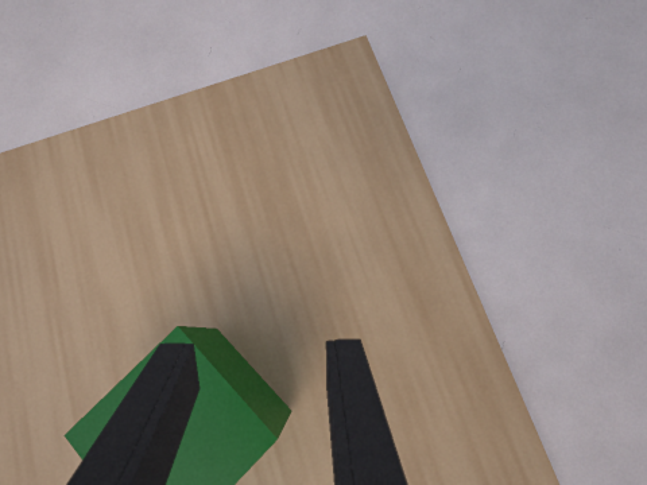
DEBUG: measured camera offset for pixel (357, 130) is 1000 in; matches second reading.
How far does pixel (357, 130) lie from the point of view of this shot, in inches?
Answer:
It looks closer to 7.1 in, so I'd double-check that 1000 in.
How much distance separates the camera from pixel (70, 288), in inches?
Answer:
6.5 in
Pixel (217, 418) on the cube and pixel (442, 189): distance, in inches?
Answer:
5 in
